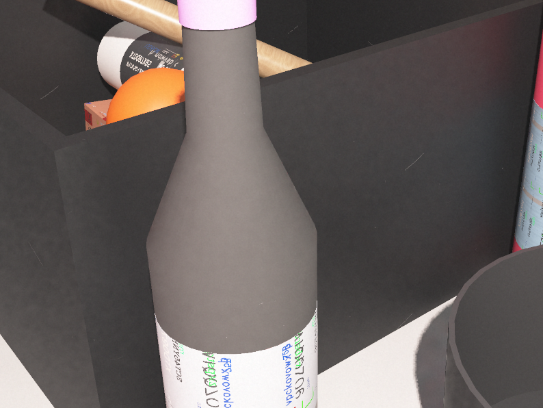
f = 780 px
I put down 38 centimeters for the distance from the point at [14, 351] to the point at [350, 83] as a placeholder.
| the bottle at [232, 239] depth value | 31 centimeters |
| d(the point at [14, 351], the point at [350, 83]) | 31 centimeters |
